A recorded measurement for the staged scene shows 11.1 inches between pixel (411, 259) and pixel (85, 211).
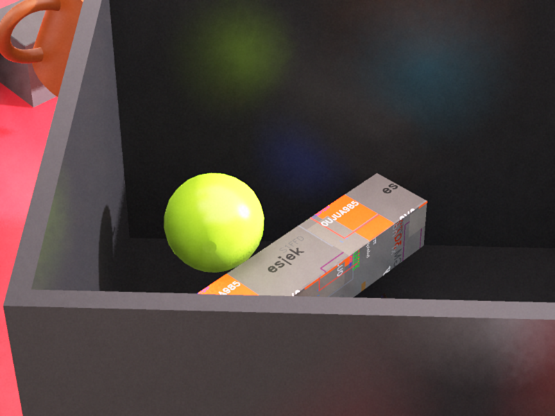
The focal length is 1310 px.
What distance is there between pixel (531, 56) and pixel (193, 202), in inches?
9.4
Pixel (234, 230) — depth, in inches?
31.3
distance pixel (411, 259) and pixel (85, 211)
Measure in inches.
11.1
